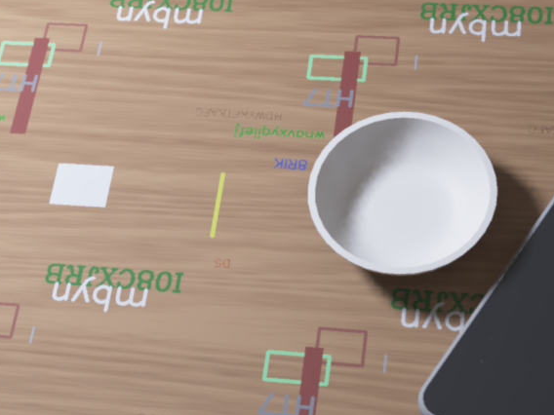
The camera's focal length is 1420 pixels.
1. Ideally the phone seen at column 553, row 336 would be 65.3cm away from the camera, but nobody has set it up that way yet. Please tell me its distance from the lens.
Around 59.1cm
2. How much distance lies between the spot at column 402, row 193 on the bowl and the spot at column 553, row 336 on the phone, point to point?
Around 9.6cm
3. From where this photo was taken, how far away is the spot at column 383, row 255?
Around 62.1cm
